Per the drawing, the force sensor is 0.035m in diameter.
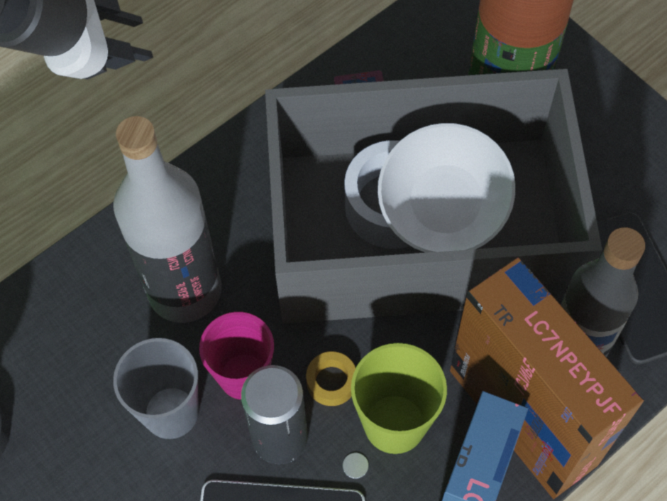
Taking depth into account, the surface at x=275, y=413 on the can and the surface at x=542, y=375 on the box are 0.227m apart.
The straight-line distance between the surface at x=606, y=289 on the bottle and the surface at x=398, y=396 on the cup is 0.244m.
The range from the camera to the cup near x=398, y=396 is 1.128m.
